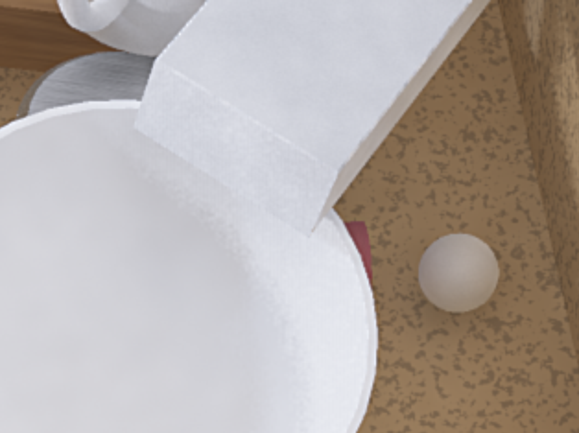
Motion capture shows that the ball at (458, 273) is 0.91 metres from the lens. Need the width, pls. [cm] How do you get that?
Distance from the camera = 91.0 cm (your figure)
Edges: (419, 273), (496, 273)
Apparent size = 496 - 419 = 77 px
Focal length ≈ 2350 px
Actual size = distance from the camera · apparent size / focal length = 91.0 · 77 / 2350 = 3.0 cm
